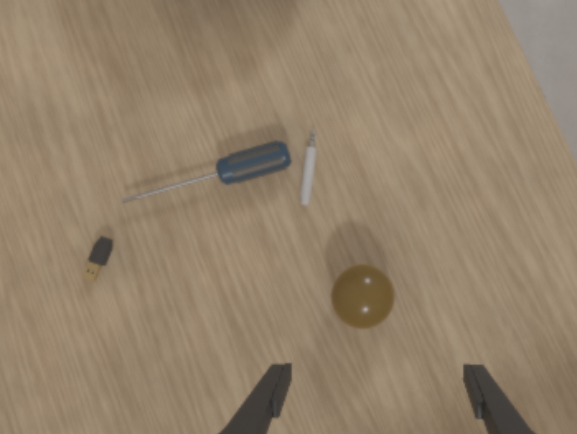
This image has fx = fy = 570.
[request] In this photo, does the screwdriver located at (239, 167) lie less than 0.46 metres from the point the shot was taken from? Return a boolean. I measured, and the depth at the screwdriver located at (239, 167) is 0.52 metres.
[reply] false
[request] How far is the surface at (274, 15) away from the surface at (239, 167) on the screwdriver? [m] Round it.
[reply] 0.16 metres
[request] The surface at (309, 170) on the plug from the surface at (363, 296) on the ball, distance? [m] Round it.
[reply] 0.13 metres
